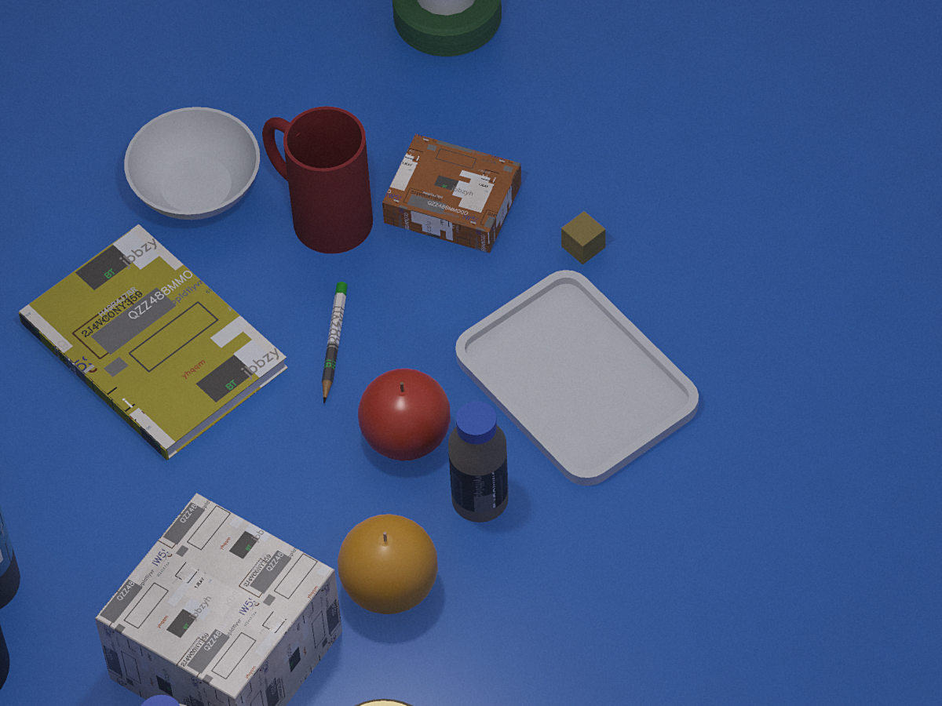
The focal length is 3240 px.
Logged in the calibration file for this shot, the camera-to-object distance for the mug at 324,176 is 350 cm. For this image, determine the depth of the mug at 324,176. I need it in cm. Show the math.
Depth = 350.0 cm (from the question)
So the depth is 350.0 cm.
